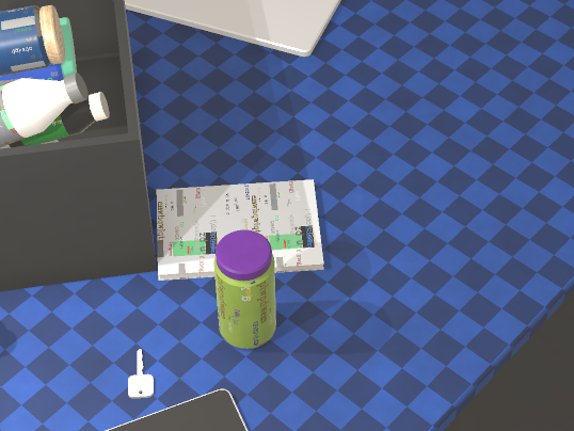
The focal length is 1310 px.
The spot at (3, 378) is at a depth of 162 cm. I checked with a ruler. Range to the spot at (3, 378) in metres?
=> 1.62 meters.
